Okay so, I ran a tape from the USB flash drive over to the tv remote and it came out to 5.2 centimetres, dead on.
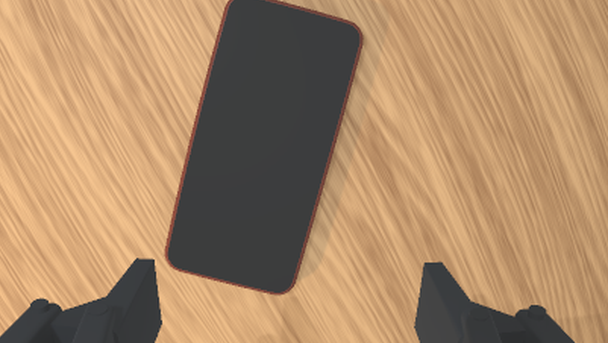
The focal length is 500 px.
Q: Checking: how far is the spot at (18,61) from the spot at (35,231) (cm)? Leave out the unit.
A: 9.6
